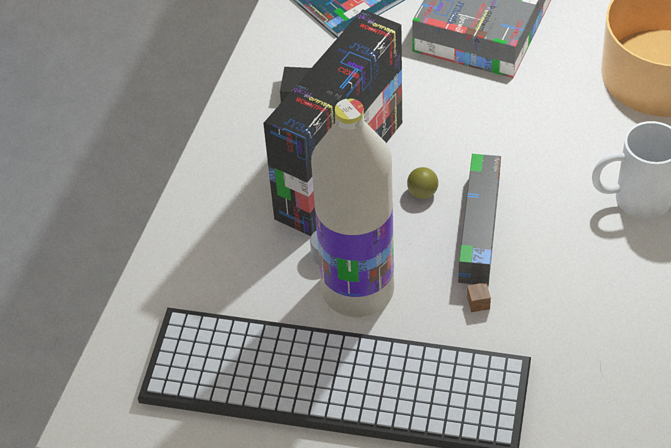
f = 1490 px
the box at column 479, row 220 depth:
1.8 m.
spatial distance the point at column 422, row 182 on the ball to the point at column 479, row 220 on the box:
0.1 m.
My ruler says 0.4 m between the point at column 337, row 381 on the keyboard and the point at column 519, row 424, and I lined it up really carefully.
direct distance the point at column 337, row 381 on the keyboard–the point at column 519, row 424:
0.4 m.
